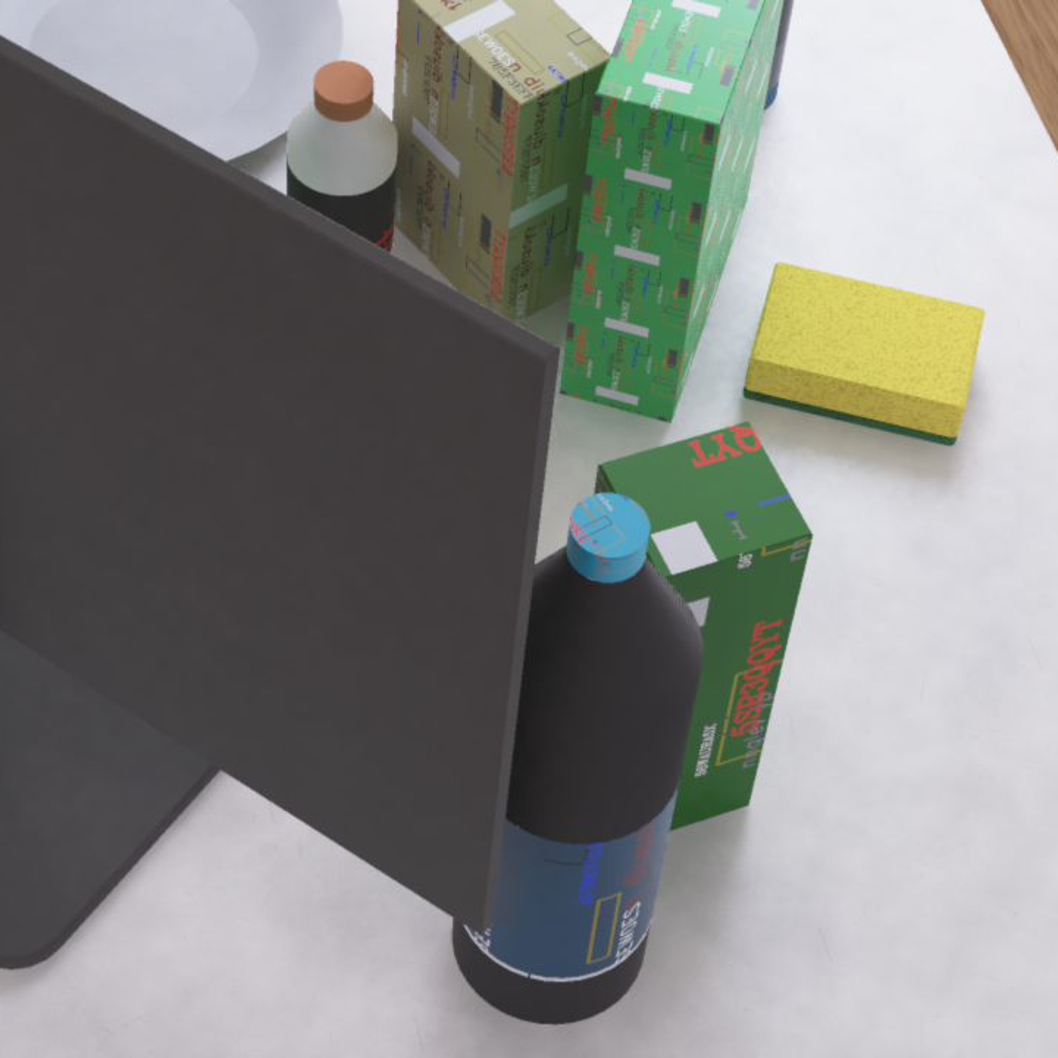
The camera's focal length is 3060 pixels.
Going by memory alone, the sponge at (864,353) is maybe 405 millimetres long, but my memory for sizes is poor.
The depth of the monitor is 1181 millimetres.
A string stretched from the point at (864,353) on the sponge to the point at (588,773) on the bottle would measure 443 millimetres.
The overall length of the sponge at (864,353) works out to 111 millimetres.
